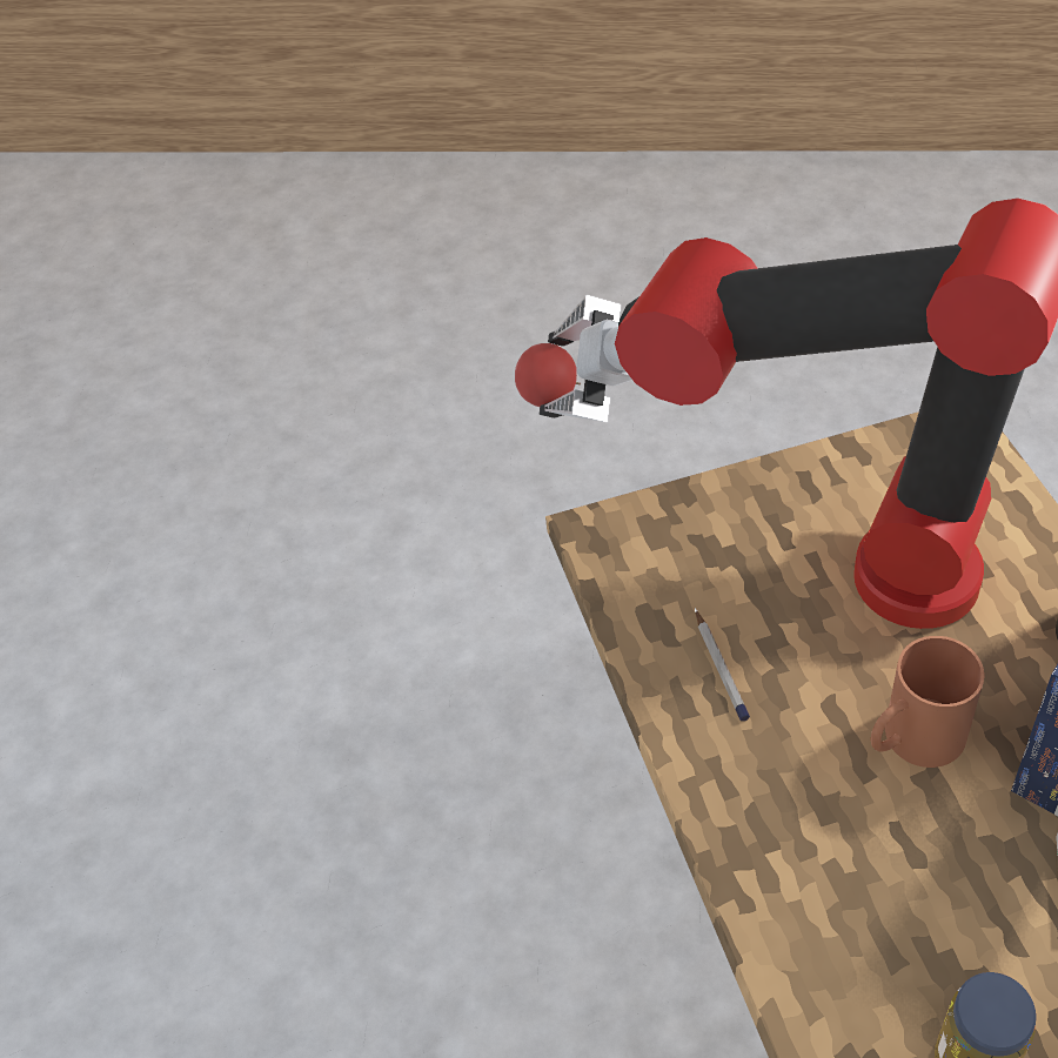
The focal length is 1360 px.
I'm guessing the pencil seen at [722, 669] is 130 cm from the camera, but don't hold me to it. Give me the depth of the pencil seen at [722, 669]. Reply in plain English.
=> Somewhere near 140 cm.
